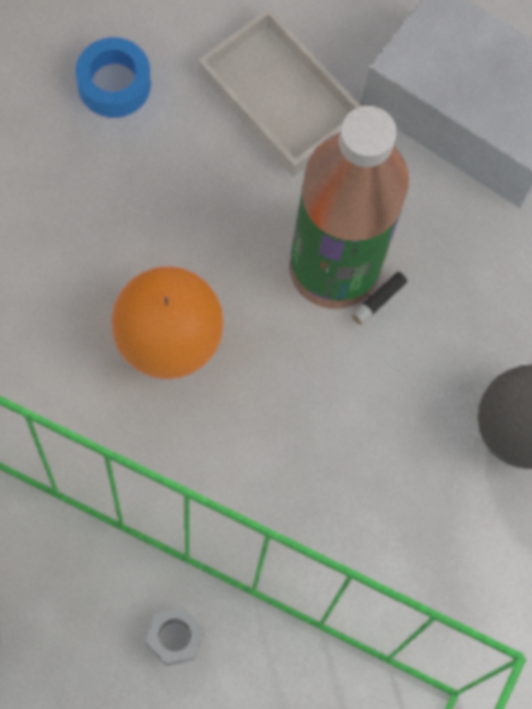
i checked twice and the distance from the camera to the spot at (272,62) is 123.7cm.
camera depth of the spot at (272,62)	123.7cm.
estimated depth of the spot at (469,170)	120.7cm.
